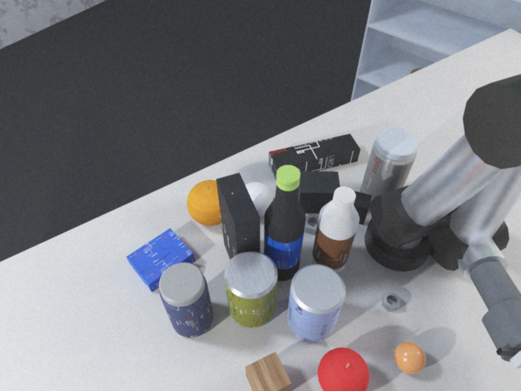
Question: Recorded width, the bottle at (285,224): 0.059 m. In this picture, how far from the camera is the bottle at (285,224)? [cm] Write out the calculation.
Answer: True size ≈ 5.9 cm (given)
Edges: (264, 222), (305, 223)
Apparent size = √((305 - 264)² + (223 - 222)²) = 41 px
Focal length ≈ 410 px
Distance from the camera = focal length × true size / apparent size = 410 × 5.9 / 41 = 59.0 cm
